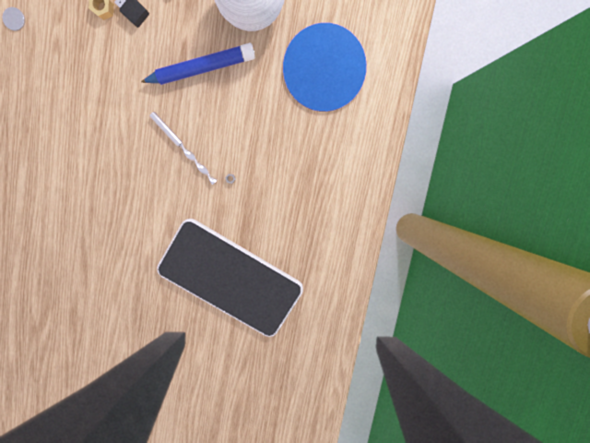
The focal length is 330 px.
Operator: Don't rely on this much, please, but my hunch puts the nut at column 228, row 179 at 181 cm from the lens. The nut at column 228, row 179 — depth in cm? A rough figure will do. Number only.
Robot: 37
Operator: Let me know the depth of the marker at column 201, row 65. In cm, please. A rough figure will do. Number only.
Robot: 33
